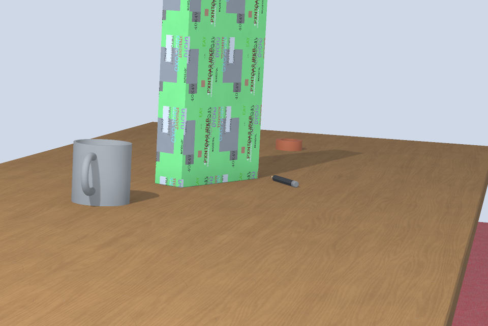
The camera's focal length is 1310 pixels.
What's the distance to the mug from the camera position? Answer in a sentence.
The depth of the mug is 1.7 m.
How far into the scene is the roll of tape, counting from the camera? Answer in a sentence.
Along the camera's viewing axis, the roll of tape is 2.5 m out.
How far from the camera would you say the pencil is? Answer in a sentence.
Seen from the camera, the pencil lies at a depth of 2 m.
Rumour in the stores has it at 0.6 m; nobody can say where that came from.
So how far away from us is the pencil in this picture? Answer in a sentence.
The pencil sits 2 m from the camera.
